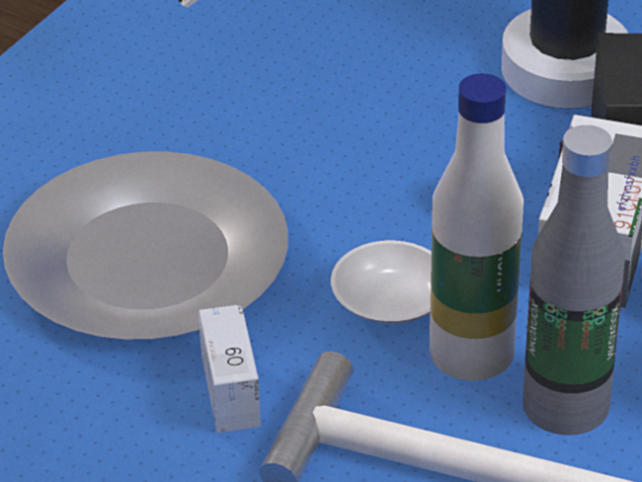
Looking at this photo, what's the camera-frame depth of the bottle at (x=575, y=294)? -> 142cm
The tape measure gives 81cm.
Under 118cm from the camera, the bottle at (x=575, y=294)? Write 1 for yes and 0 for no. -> 1
